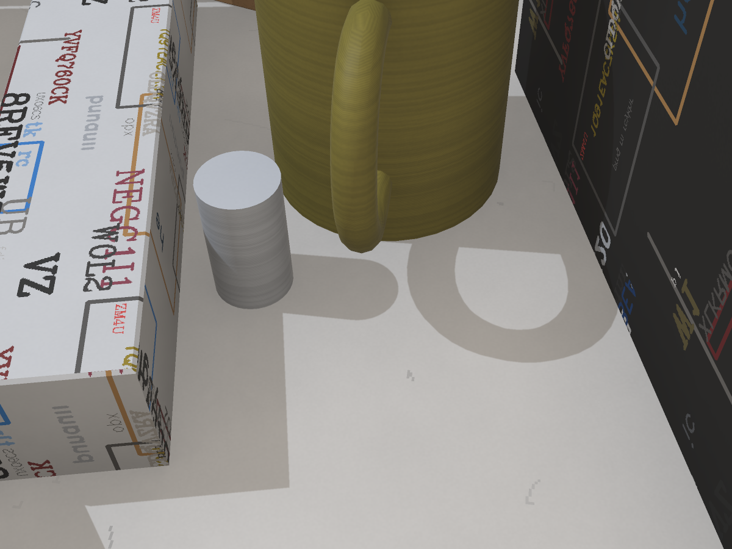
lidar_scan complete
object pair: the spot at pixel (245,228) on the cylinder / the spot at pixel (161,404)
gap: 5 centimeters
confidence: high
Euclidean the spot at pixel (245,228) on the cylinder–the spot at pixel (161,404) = 5 centimeters
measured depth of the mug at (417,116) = 24 centimeters
